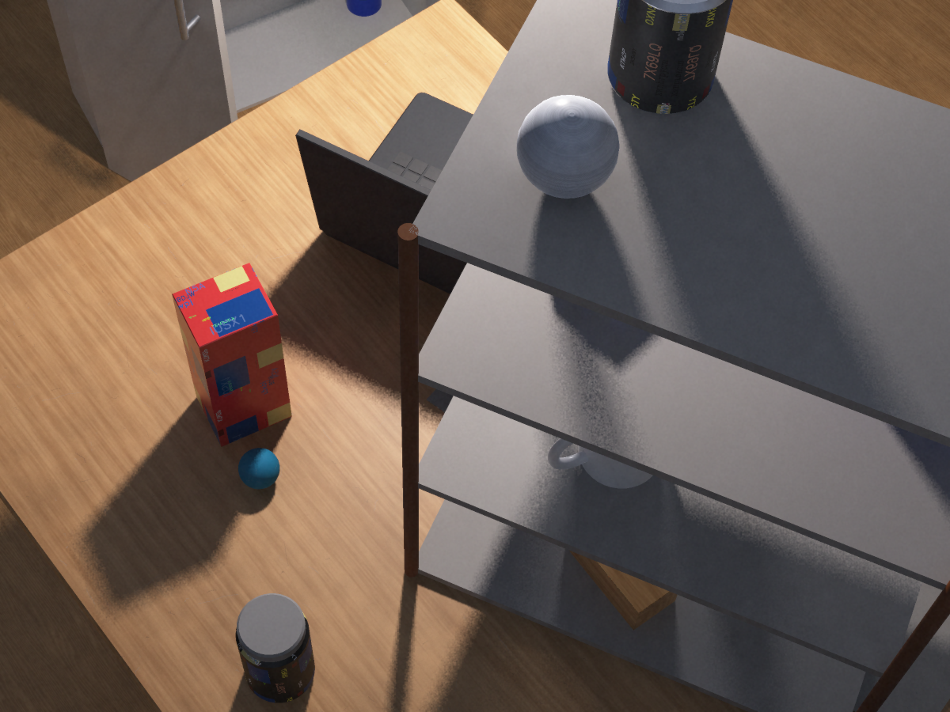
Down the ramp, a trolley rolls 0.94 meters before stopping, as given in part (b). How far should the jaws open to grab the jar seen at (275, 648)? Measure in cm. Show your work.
Depth ≈ 143.8 cm
Edge pixels: (241, 657), (310, 638)
Size in the image = √((310 − 241)² + (657 − 638)²) = 72 px
Focal length ≈ 1680 px
True size = depth × size in the image ÷ focal length = 143.8 × 72 ÷ 1680 = 6.2 cm
